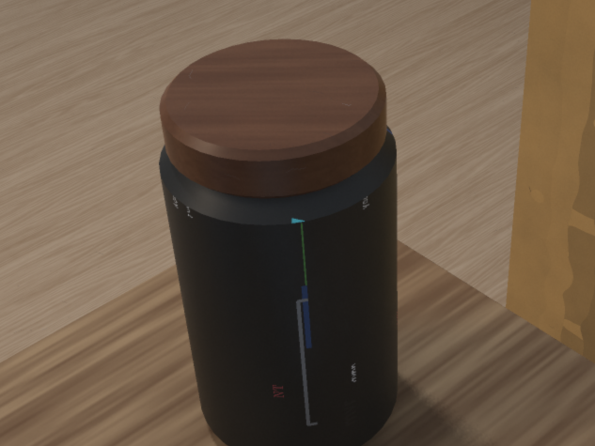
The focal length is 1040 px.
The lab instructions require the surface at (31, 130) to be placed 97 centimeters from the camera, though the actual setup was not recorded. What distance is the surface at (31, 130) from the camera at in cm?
223

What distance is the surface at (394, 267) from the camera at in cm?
30

